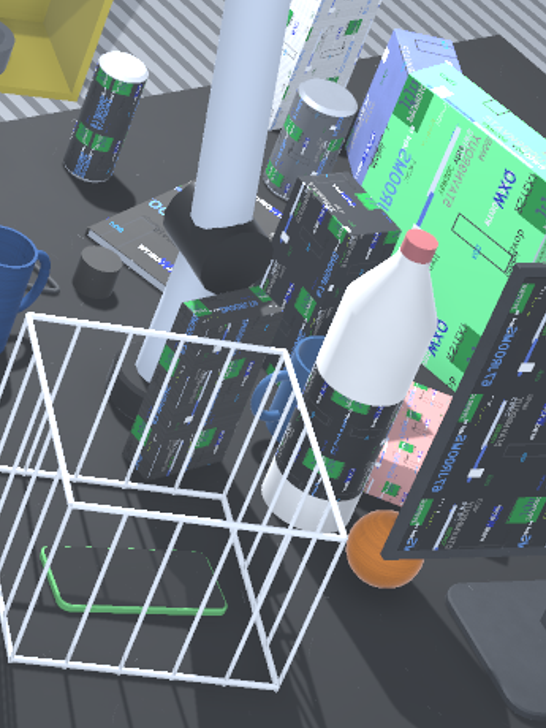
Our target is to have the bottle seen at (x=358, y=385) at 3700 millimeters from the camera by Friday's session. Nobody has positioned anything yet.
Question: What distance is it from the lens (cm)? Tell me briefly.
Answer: Around 288 centimeters.

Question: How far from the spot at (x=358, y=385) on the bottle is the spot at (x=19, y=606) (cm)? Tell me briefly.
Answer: Around 37 centimeters, point to point.

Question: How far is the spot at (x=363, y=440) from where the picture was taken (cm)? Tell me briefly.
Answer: Approximately 292 centimeters.

